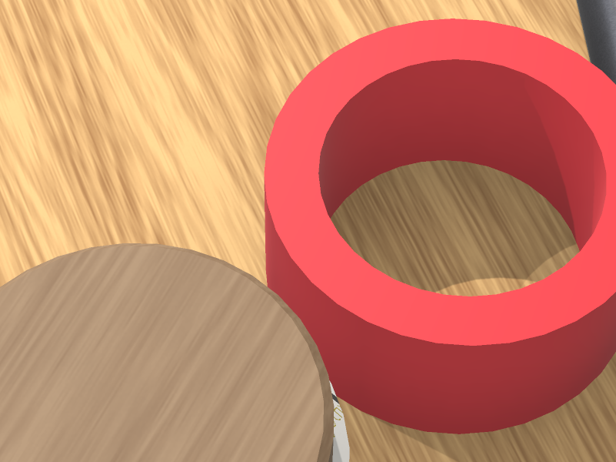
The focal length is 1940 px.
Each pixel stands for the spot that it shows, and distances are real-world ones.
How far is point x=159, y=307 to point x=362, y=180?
19.1 centimetres.
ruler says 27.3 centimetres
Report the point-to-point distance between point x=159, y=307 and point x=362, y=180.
27.3 centimetres.
